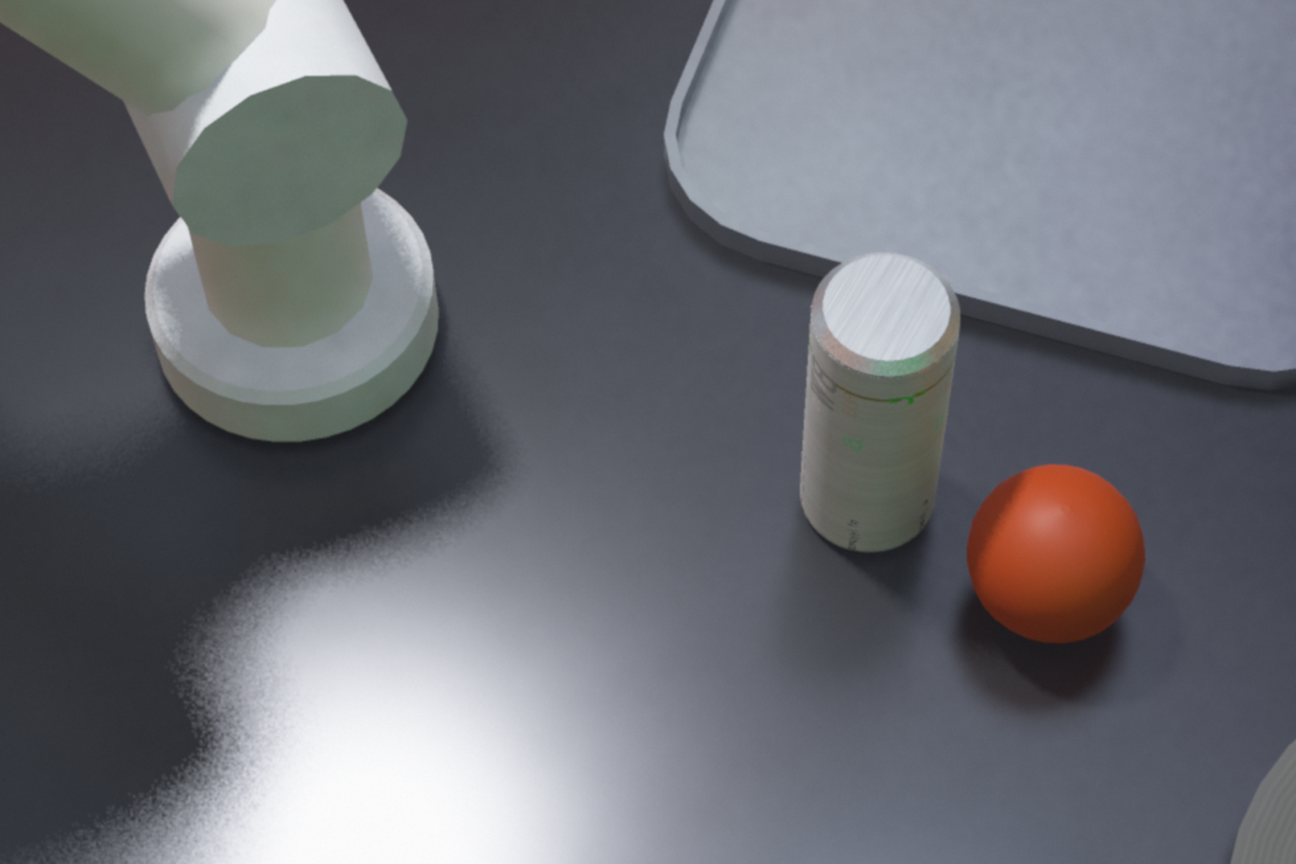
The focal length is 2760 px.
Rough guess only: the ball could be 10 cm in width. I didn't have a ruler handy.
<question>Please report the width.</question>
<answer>6.5 cm</answer>
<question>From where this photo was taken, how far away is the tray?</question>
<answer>120.7 cm</answer>
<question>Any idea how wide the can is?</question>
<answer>5.1 cm</answer>
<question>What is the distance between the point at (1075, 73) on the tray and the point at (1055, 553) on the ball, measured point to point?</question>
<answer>28.1 cm</answer>
